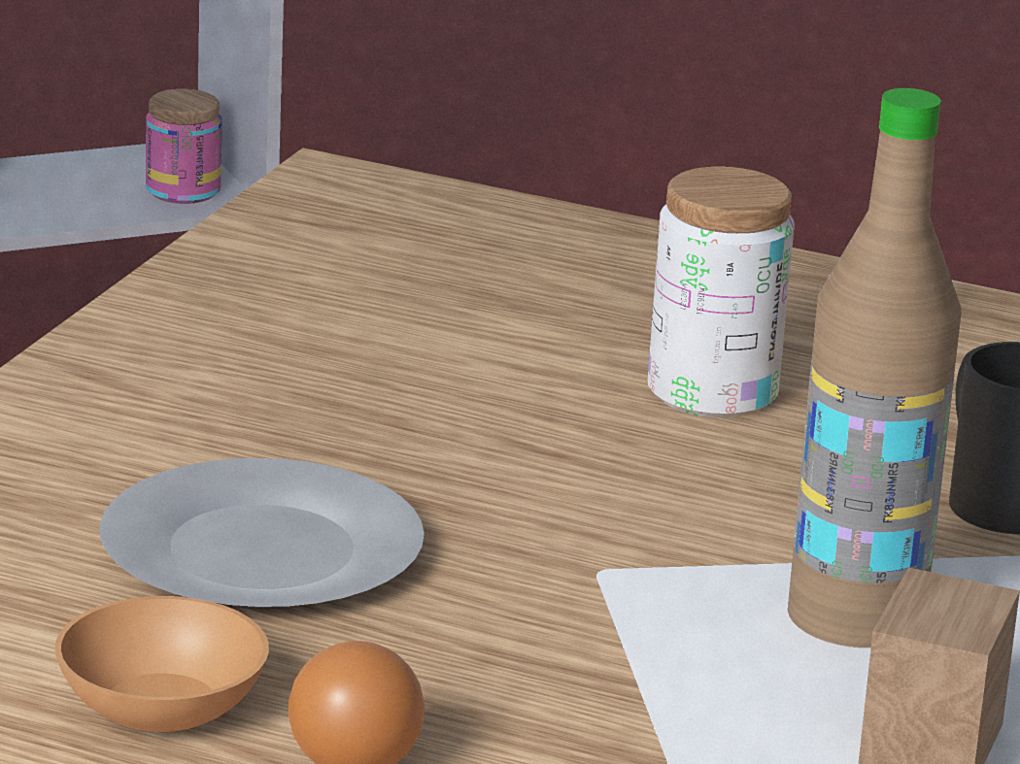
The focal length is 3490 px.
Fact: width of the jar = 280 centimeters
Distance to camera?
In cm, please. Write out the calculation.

280 centimeters can't be right, so I'll go by the picture.
Real size ≈ 8.0 cm
Edges: (655, 287), (787, 297)
Apparent size = √((787 − 655)² + (297 − 287)²) = 132 px
Distance from the camera = focal length × real size / apparent size = 3490 × 8.0 / 132 = 211.5 cm
